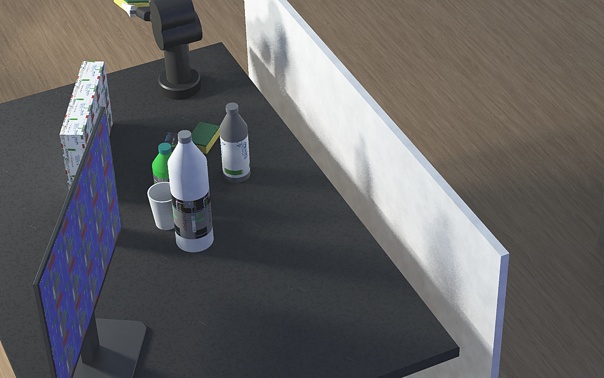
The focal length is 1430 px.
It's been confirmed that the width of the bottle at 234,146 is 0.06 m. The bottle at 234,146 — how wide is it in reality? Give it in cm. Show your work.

Physical size = 6.0 cm (your figure)
Answer: 6.0 cm
